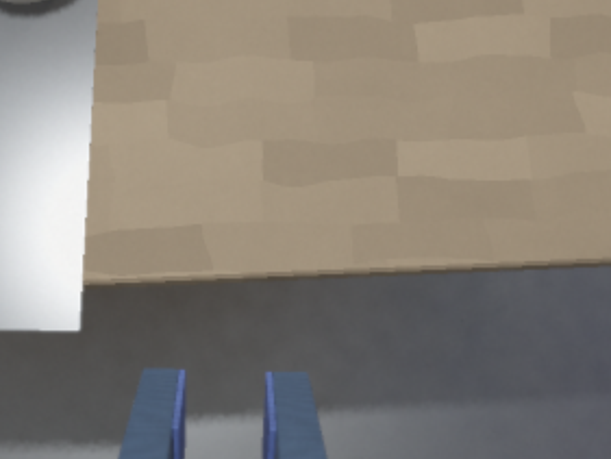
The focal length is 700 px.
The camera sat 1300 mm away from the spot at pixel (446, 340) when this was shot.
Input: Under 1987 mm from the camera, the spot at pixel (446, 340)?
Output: Yes.
